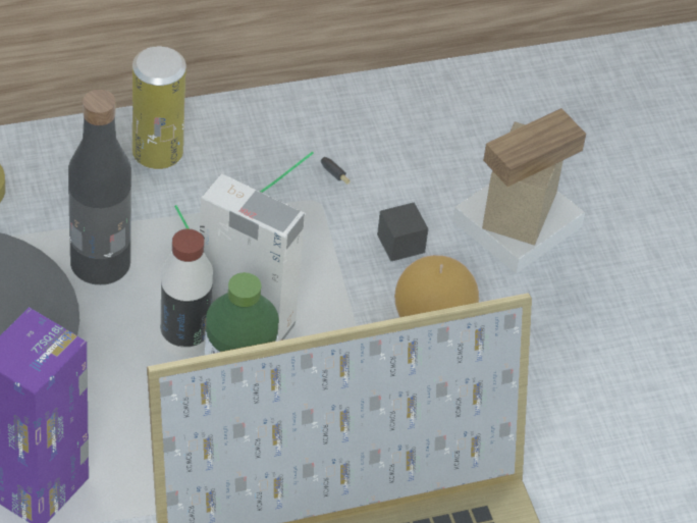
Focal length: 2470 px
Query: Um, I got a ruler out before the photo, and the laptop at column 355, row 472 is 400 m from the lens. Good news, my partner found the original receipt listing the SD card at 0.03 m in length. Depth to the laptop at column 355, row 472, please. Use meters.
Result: It looks closer to 2.24 m, so I'd double-check that 400 m.
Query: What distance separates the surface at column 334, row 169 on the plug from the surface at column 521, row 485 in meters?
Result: 0.43 m
